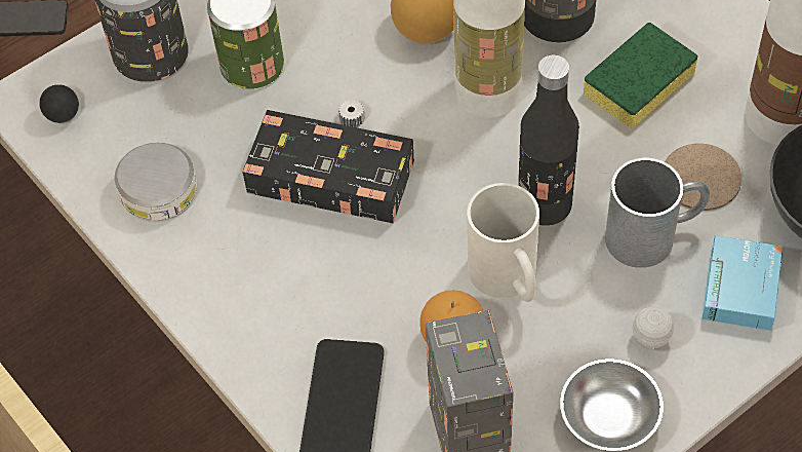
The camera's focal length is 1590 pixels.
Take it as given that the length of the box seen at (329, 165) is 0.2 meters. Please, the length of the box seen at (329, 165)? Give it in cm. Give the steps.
Actual size = 20.0 cm (your figure)
There's nothing to calculate: the length is 20.0 cm.
